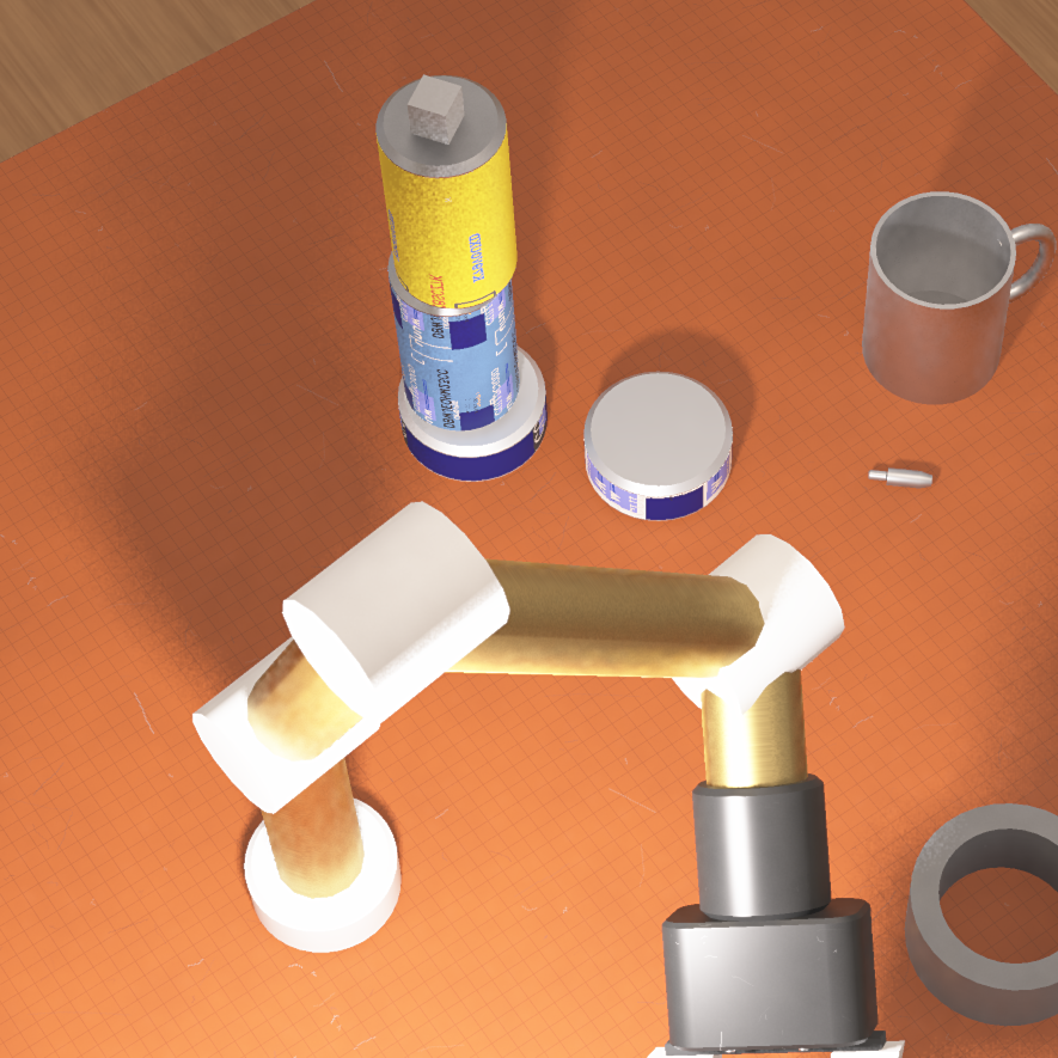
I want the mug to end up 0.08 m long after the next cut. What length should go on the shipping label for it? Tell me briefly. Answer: It's 0.12 m long.
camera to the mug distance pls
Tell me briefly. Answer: 1.8 m or so.
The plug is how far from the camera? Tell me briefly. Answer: Close to 1.74 m.
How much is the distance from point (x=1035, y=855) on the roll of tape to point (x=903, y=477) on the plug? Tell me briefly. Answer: Around 0.25 m.
